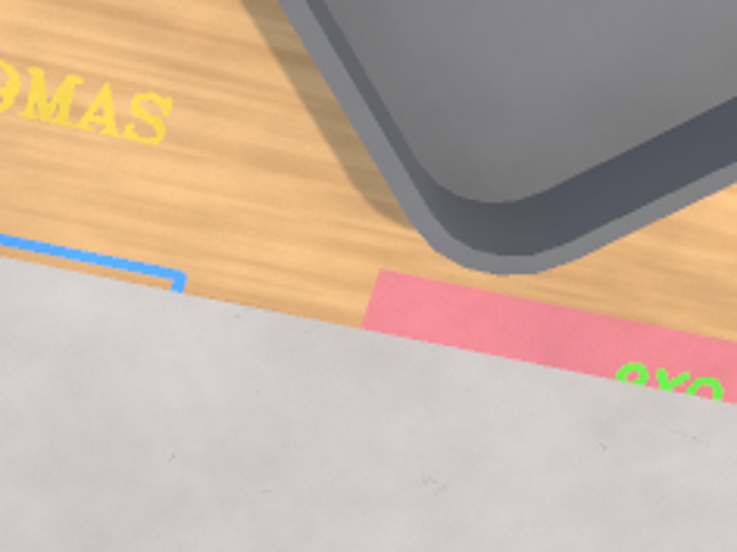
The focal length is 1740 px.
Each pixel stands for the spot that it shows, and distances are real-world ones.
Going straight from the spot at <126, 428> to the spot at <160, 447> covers 1.3 centimeters.
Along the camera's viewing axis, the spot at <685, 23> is 47.7 centimeters out.
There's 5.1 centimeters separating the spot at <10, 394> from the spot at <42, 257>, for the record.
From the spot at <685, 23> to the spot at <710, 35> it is 0.8 centimeters.
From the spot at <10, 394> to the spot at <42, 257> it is 5.1 centimeters.
